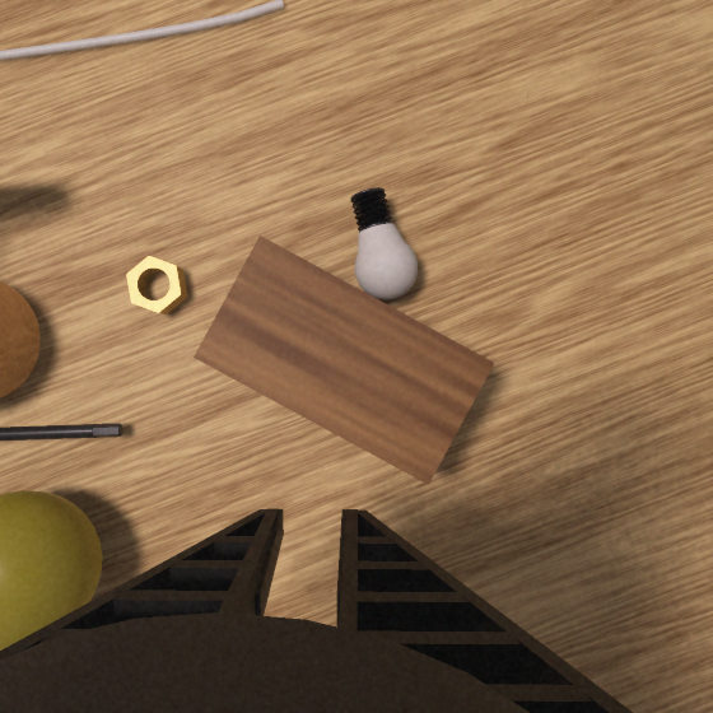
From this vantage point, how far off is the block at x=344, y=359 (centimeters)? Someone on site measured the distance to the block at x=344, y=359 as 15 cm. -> 15 cm
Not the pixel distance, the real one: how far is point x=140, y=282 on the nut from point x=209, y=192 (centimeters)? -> 3 cm
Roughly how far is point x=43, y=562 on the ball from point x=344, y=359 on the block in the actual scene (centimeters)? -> 9 cm
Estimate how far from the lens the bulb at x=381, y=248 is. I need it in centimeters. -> 16 cm
